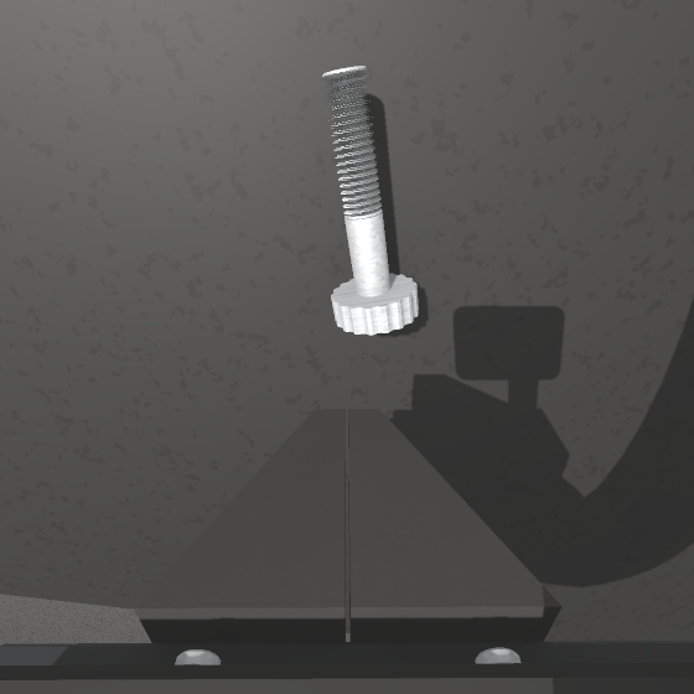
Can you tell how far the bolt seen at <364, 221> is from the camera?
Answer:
158 mm
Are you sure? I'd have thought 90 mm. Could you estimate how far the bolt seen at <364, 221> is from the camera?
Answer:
158 mm
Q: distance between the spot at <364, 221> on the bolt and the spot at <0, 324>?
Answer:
190 mm
